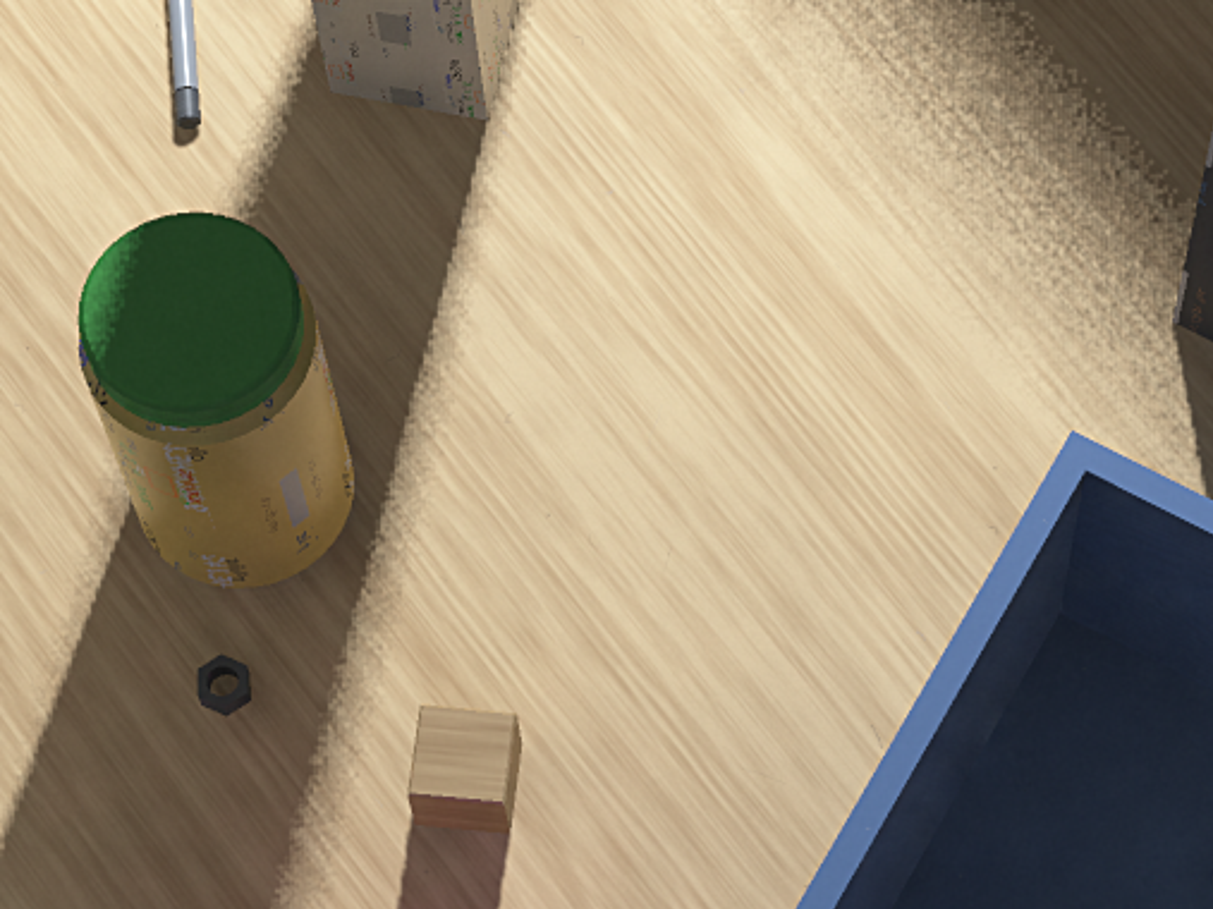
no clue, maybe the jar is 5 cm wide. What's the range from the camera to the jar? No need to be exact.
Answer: 117 cm.
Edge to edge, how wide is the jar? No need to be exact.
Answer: 7 cm.
